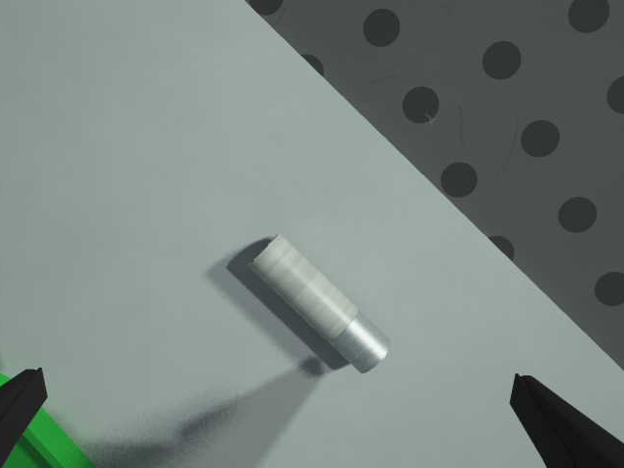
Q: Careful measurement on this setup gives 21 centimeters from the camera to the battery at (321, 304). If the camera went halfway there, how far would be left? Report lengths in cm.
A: 10.5 centimeters
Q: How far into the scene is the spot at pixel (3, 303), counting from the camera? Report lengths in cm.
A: 24.4 centimeters
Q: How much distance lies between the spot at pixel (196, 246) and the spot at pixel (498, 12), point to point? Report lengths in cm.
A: 16 centimeters
